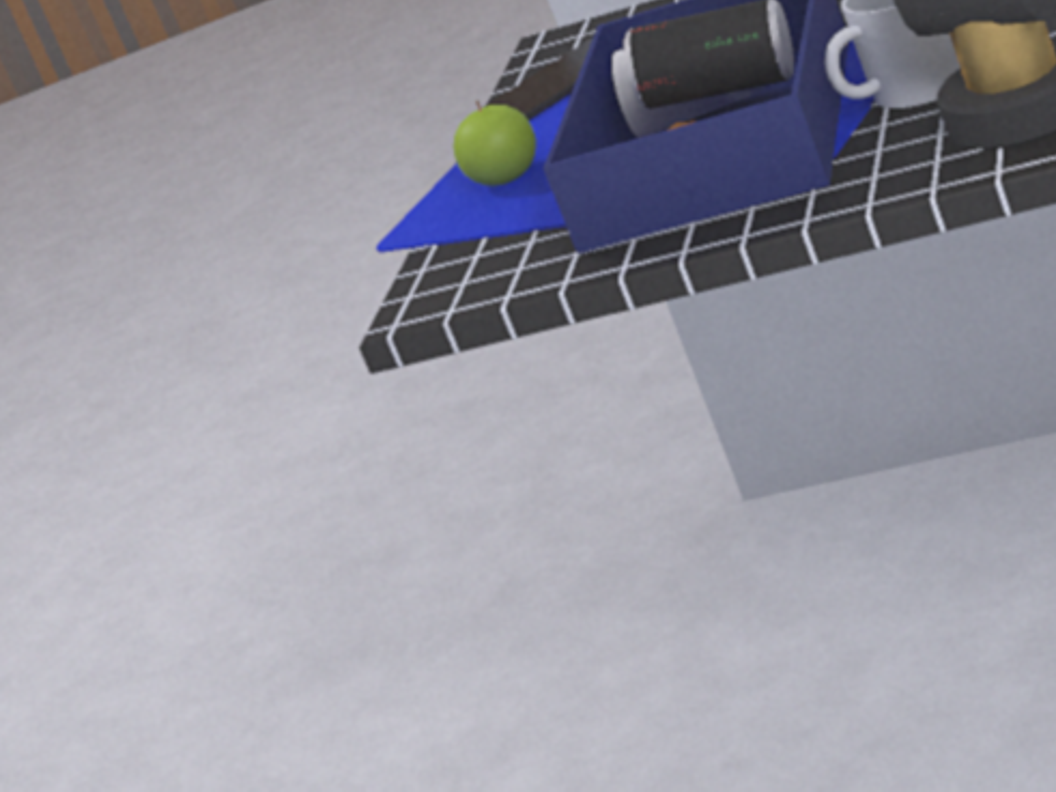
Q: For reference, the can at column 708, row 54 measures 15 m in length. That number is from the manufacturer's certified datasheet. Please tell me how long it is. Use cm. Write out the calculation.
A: 15 m can't be right, so I'll go by the picture.
Distance from the camera ≈ 201.1 cm
Edges: (628, 71), (787, 37)
Span in the image = √((787 - 628)² + (71 - 37)²) = 163 px
Focal length ≈ 2590 px
Physical span = distance from the camera · span in the image / focal length = 201.1 · 163 / 2590 = 12.7 cm
